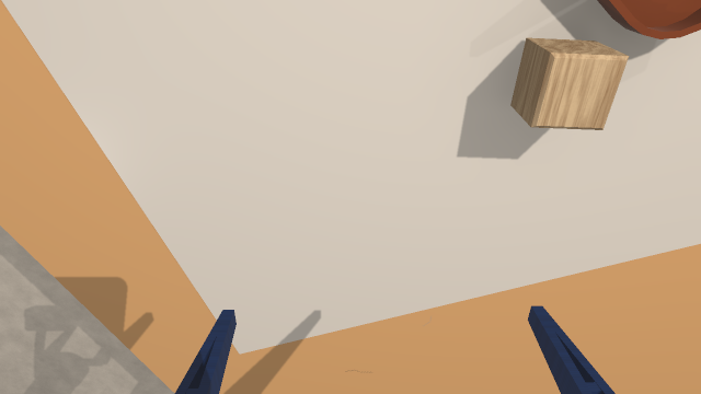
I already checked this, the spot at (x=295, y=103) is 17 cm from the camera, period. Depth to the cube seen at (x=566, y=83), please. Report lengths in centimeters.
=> 14.2 cm
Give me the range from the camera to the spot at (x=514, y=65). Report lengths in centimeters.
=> 16.3 cm
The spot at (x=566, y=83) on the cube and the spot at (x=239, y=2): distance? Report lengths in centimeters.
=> 11 cm
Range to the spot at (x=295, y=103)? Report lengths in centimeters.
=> 17 cm
